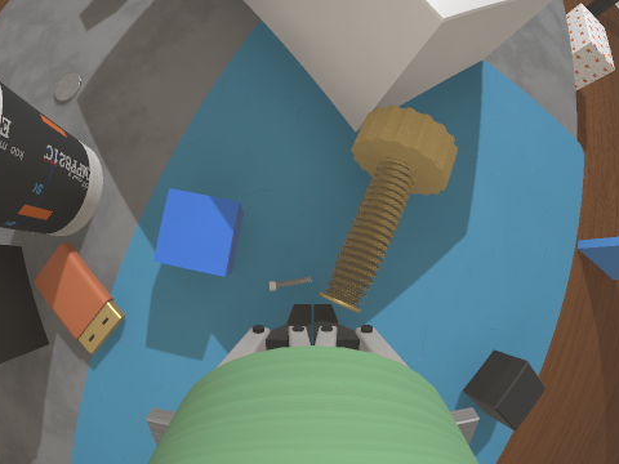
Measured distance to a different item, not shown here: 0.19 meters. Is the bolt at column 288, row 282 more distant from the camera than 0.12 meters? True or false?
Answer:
true
